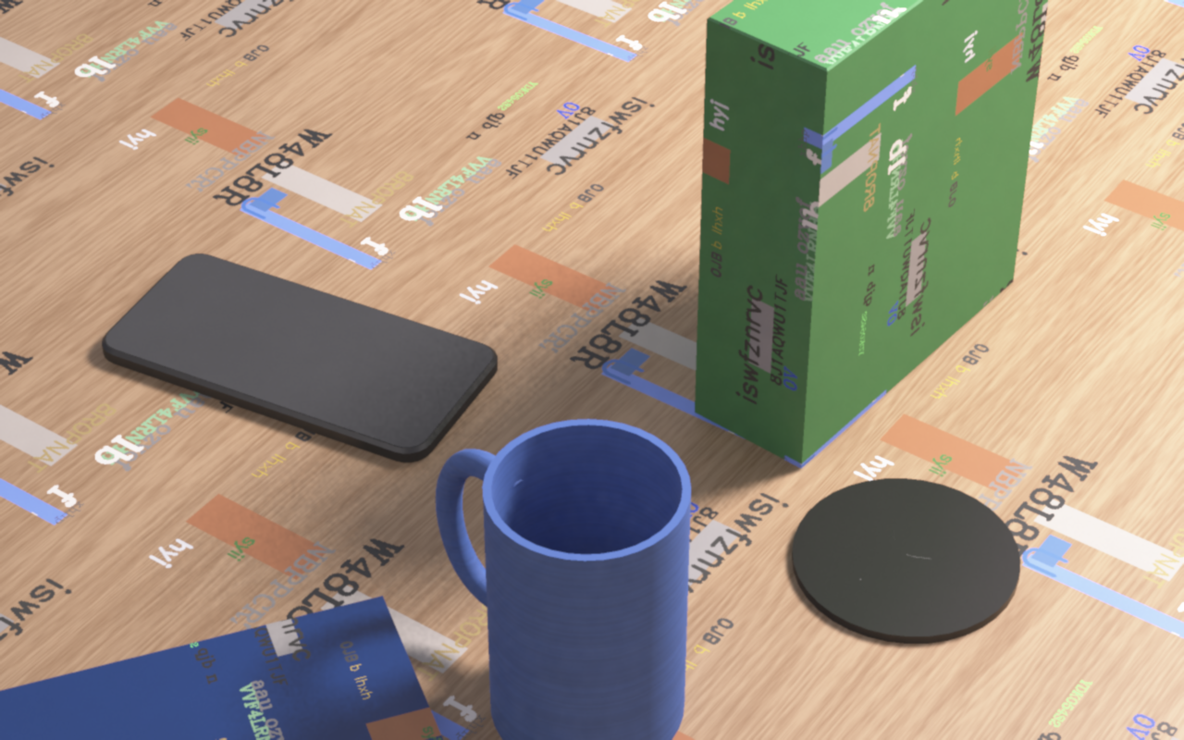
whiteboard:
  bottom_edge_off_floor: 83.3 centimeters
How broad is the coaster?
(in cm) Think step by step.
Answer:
Distance ~ 106.6 cm
Opposite edges: (792, 561), (1019, 561)
Size in pixels = 1019 - 792 = 227 px
Focal length ~ 2740 px
Actual size = distance * size in pixels / focal length = 106.6 * 227 / 2740 = 8.8 cm
